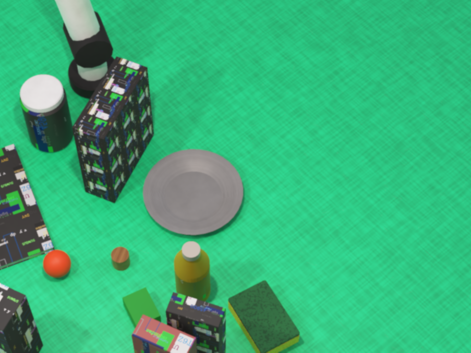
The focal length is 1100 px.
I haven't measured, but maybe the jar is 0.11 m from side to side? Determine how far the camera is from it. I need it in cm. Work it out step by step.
Actual size ≈ 8.2 cm
Edge pixels: (24, 119), (68, 107)
Apparent size = √((68 − 24)² + (119 − 107)²) = 46 px
Depth = focal length × actual size ÷ apparent size = 1100 × 8.2 ÷ 46 = 196.1 cm
